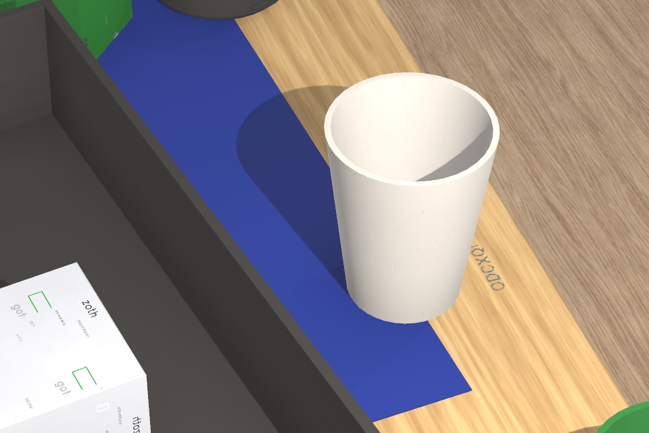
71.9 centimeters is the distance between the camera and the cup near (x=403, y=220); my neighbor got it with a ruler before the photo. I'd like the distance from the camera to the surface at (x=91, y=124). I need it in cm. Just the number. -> 81.4
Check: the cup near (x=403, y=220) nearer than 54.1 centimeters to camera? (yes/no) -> no
